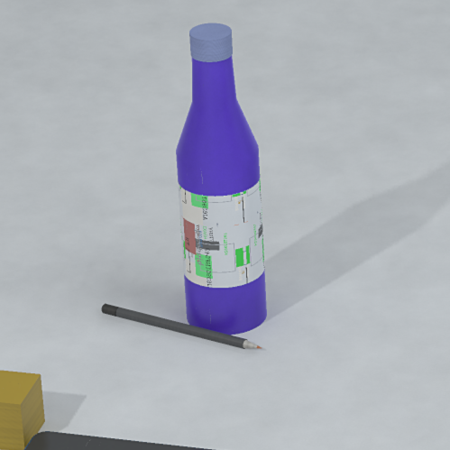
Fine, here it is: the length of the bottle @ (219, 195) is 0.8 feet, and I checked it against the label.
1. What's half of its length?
0.4 feet.
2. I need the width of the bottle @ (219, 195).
Approximately 0.2 feet.
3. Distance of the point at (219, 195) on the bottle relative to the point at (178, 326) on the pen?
Approximately 0.4 feet.
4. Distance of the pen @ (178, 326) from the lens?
Approximately 7.6 feet.
